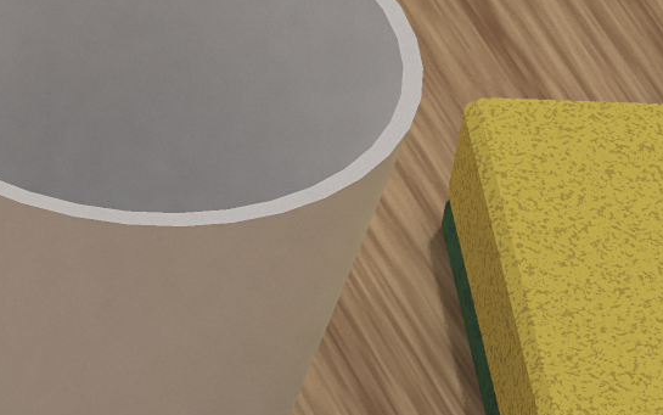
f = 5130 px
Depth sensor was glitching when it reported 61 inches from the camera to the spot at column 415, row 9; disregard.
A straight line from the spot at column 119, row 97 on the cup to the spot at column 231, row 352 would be 3 inches long.
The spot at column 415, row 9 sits 36 inches from the camera.
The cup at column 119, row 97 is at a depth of 32 inches.
